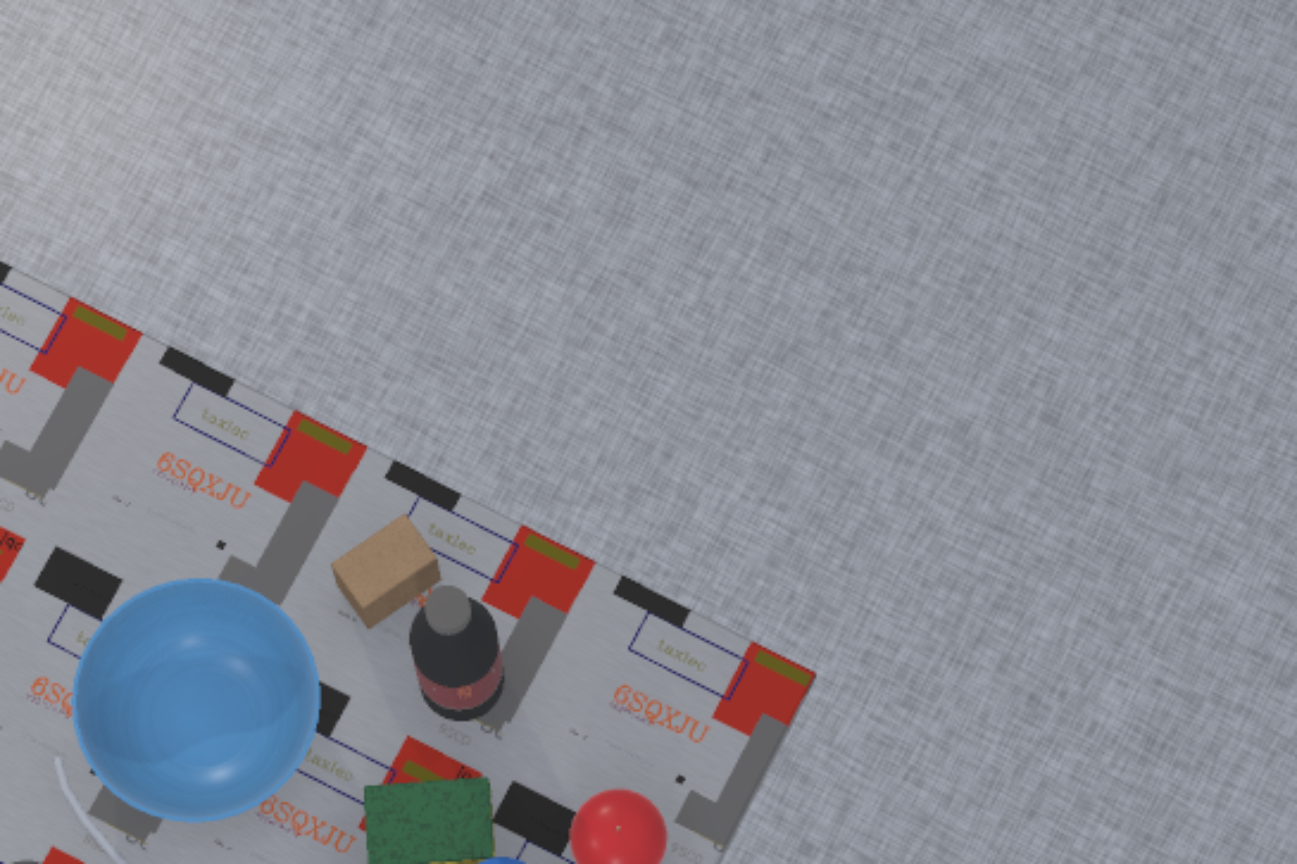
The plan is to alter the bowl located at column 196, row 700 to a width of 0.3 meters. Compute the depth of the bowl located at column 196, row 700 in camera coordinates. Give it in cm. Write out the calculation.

Actual size ≈ 17.1 cm
Edges: (108, 787), (283, 612)
Size in the image = √((283 − 108)² + (787 − 612)²) = 247 px
Focal length ≈ 5130 px
Distance from the camera = focal length × actual size ÷ size in the image = 5130 × 17.1 ÷ 247 = 355.2 cm
